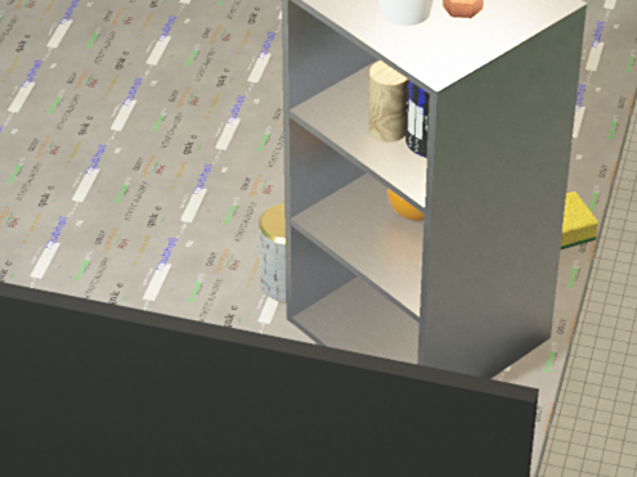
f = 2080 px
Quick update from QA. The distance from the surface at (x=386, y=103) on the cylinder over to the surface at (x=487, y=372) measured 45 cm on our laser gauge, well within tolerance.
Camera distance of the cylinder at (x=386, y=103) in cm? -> Approx. 253 cm
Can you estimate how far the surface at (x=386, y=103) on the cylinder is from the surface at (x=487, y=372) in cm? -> 45 cm
